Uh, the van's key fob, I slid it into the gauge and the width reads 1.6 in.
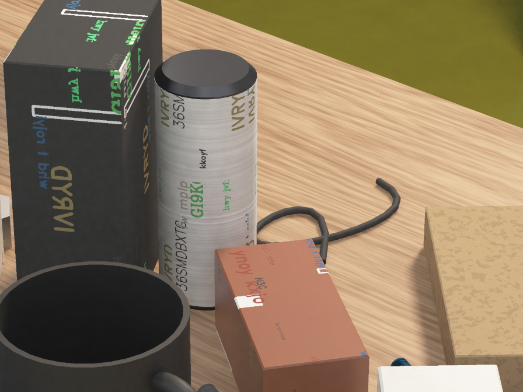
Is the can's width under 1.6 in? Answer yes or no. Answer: No.
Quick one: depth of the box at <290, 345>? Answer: 39.2 in.
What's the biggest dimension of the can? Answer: 5.5 in.
